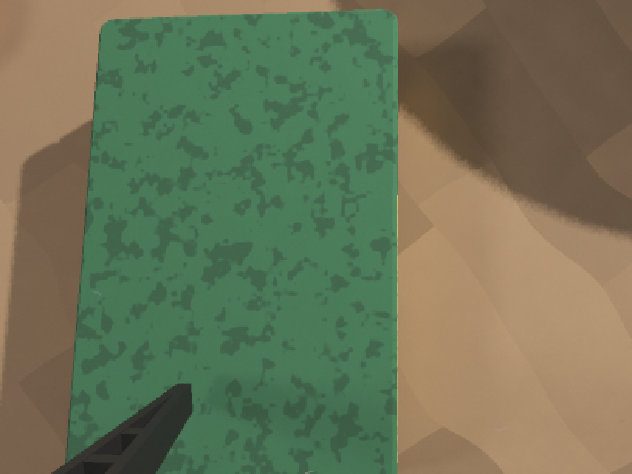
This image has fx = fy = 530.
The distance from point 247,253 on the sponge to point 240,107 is 34 millimetres.
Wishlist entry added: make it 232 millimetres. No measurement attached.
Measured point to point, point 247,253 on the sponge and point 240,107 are 34 millimetres apart.
